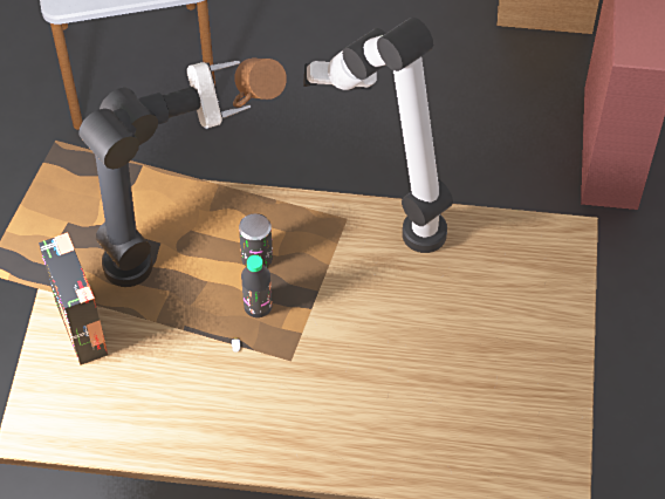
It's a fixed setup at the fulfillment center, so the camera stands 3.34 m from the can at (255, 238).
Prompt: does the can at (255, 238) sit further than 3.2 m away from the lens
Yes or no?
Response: yes

